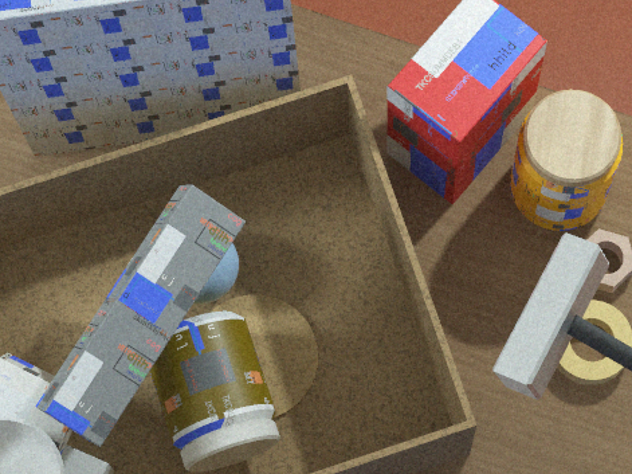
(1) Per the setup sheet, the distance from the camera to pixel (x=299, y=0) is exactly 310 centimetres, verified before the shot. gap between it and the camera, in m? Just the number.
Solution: 3.1
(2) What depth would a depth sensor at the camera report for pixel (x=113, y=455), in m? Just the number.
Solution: 2.01
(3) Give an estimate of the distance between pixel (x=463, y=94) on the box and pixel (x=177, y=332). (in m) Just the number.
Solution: 0.33
